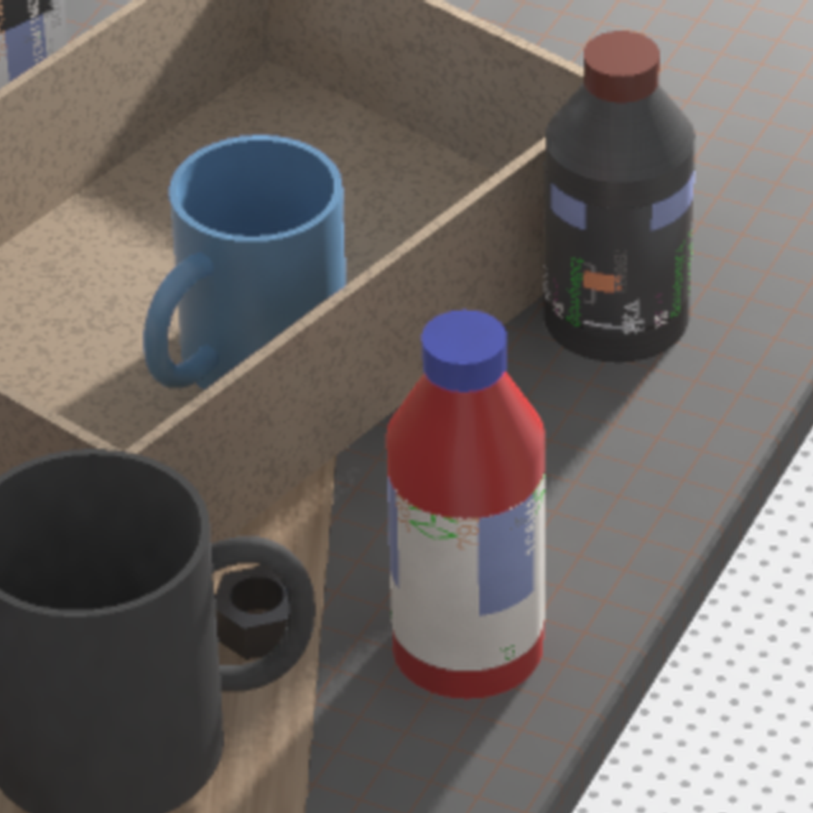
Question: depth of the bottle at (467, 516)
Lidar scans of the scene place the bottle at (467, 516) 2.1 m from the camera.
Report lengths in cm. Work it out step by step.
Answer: Depth = 210.0 cm (from the question)
So the depth is 210.0 cm.
